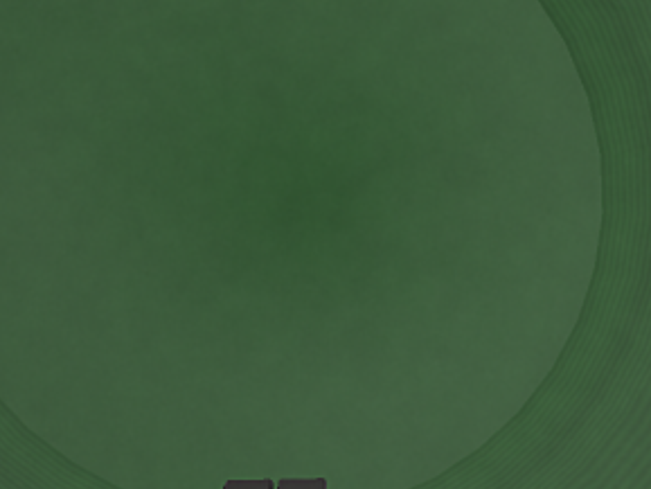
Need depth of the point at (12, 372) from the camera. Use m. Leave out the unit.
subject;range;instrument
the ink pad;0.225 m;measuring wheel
0.217
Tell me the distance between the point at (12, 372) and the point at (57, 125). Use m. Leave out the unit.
0.059
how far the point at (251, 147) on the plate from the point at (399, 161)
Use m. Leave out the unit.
0.032
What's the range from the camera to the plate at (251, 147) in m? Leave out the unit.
0.201
